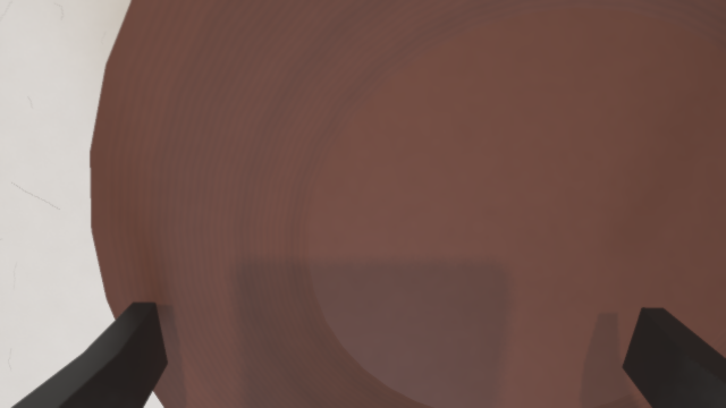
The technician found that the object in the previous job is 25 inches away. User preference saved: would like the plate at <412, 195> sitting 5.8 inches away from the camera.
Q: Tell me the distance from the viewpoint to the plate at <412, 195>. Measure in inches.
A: about 4.1 inches
